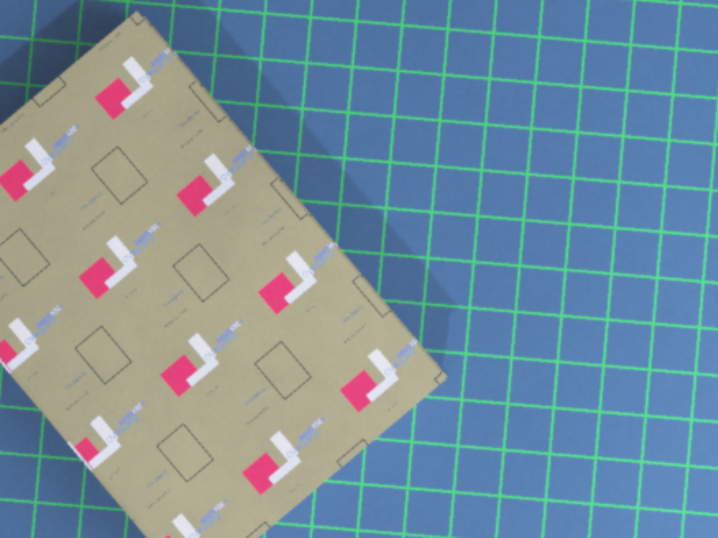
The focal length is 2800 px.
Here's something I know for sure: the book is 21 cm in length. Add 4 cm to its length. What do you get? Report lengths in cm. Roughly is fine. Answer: It works out to 25 cm.
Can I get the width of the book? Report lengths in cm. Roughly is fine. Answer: 14 cm
